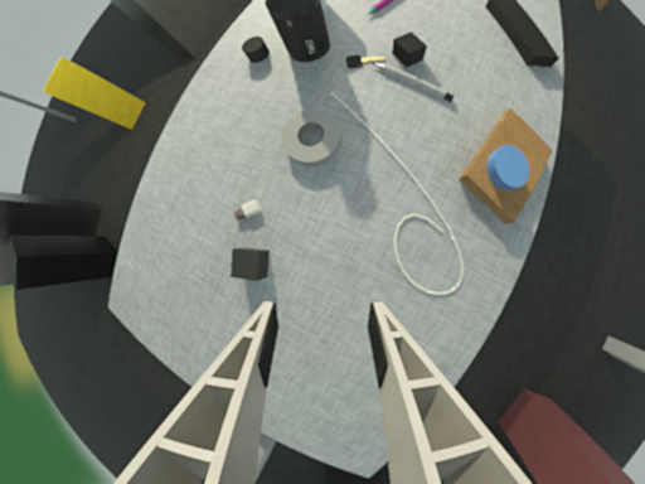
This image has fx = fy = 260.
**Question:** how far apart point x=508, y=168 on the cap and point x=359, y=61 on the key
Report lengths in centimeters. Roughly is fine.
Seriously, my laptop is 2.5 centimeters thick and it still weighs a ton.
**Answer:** 23

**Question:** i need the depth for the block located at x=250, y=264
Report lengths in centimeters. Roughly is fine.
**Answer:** 28

